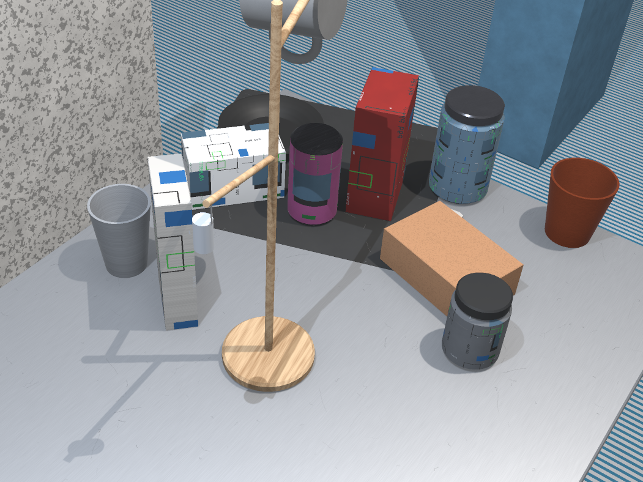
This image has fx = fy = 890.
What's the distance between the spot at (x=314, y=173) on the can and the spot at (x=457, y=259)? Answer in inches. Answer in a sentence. I get 8.1 inches.
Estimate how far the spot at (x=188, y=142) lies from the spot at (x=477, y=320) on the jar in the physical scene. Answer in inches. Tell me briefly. 17.7 inches or so.
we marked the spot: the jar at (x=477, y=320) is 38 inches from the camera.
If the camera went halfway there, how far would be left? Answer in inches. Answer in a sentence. That comes to 19 inches.
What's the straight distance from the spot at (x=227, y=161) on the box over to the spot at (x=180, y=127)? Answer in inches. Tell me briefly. 56.3 inches
